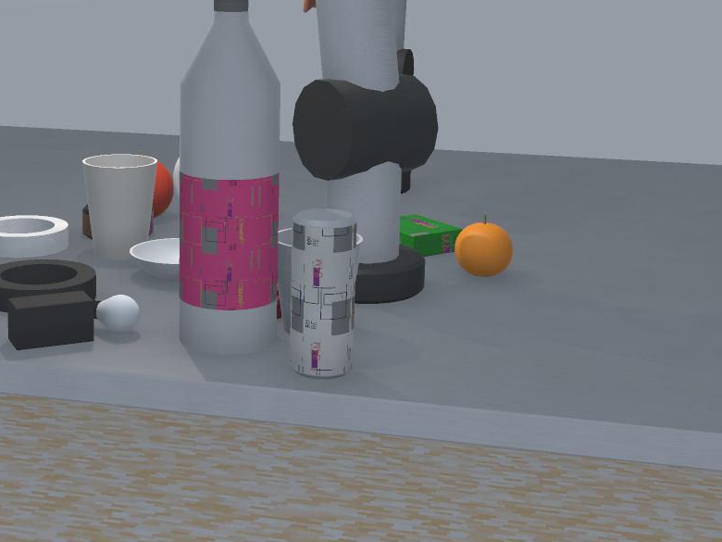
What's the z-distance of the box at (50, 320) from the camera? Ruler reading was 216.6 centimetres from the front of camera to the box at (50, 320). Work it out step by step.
Distance = 216.6 cm (given)
No estimate is needed, so the answer is 216.6 cm.
